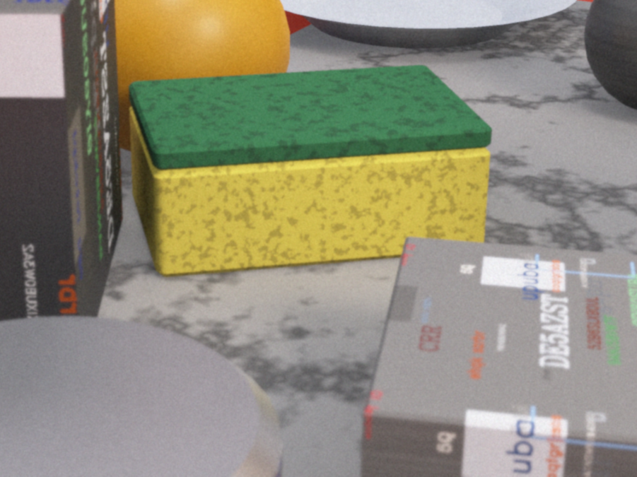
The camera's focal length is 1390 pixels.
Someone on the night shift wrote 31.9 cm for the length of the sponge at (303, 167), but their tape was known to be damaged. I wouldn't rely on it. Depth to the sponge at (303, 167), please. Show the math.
Actual size ≈ 10.3 cm
Edges: (132, 180), (489, 159)
Apparent size = √((489 - 132)² + (180 - 159)²) = 358 px
Distance = focal length · actual size / apparent size = 1390 · 10.3 / 358 = 40.0 cm
